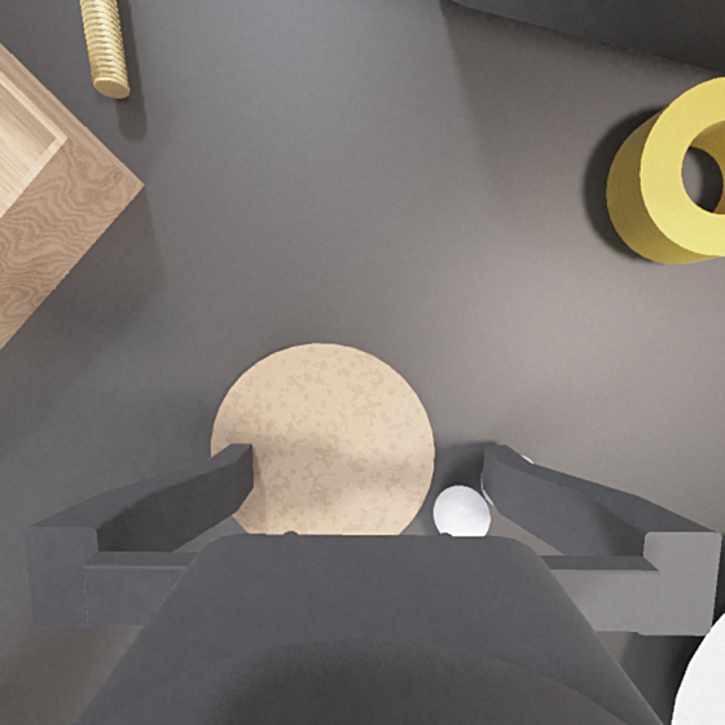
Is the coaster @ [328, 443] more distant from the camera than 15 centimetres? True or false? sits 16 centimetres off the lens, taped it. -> True.
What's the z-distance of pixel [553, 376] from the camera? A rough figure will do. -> 16 centimetres.
